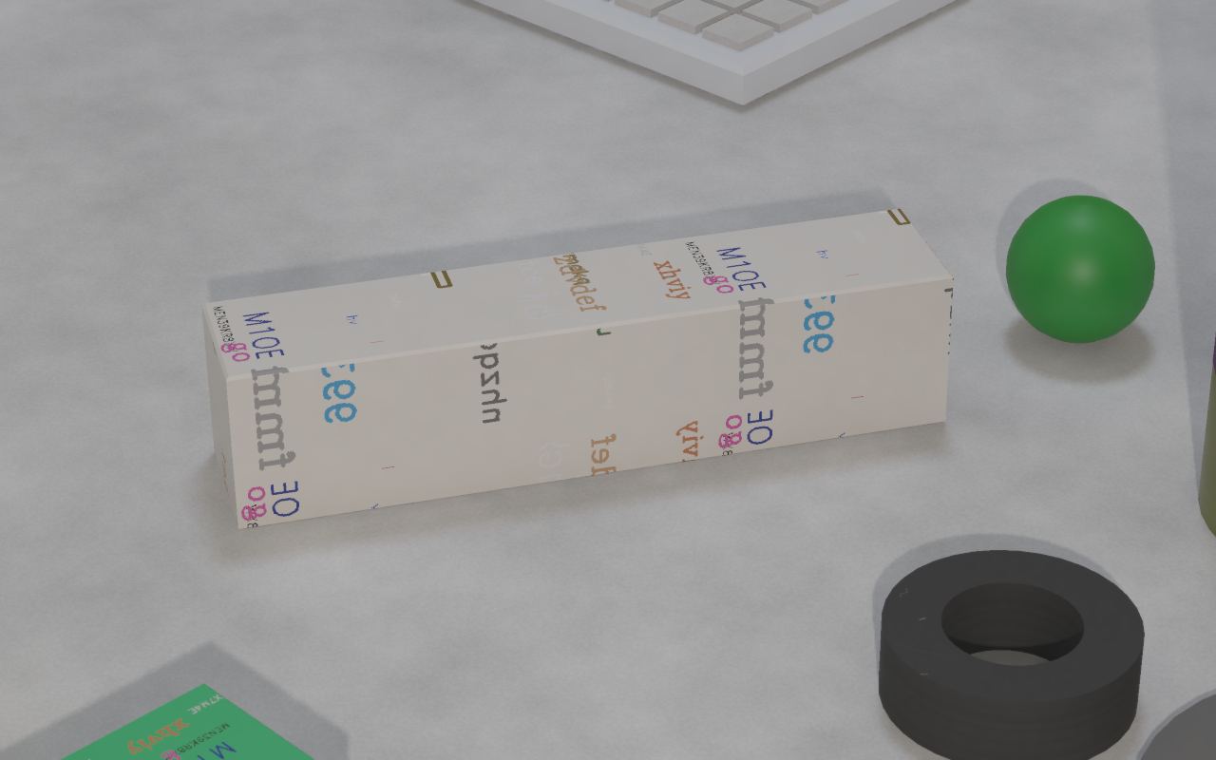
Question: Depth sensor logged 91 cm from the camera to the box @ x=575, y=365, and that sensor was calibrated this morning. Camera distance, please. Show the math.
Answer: Distance = 91.0 cm (as stated)
So the depth is 91.0 cm.
